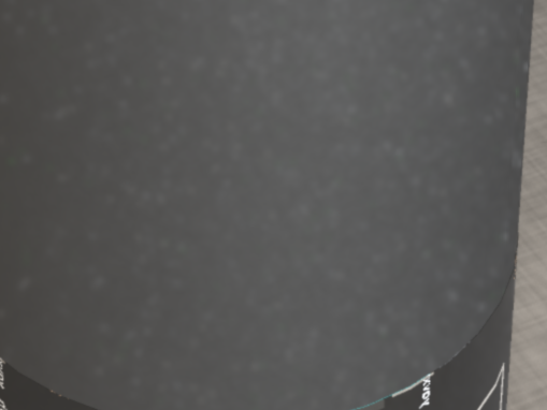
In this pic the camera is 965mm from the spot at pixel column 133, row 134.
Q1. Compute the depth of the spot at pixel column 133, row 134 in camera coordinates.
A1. 965mm

